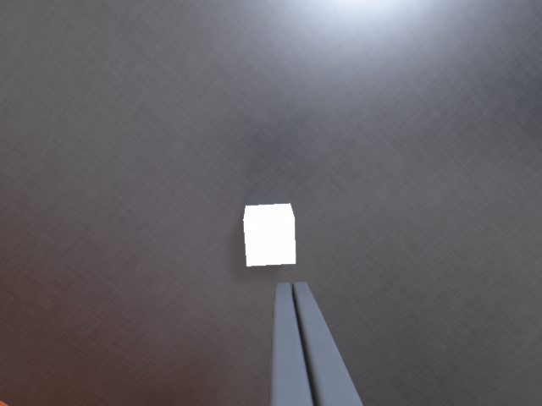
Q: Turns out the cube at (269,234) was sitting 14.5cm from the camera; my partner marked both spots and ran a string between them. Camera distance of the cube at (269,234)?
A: 14.5cm
